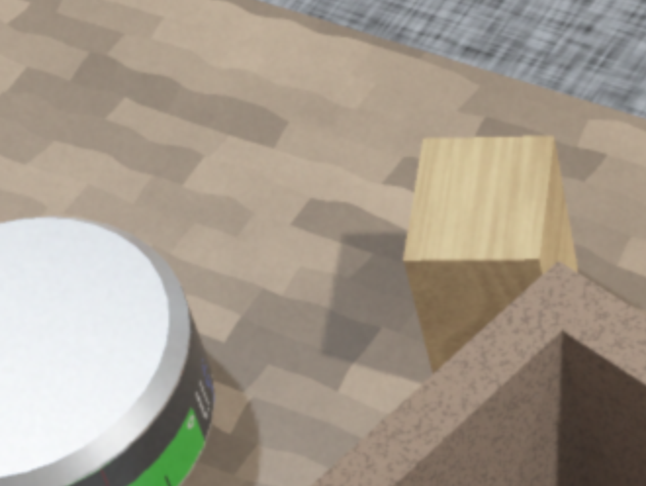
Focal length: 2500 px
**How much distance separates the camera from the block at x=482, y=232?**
Estimated at 56.5 cm.

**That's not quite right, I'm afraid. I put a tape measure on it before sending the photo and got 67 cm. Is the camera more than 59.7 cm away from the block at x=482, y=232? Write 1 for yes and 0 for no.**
1

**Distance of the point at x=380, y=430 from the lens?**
59.3 cm.

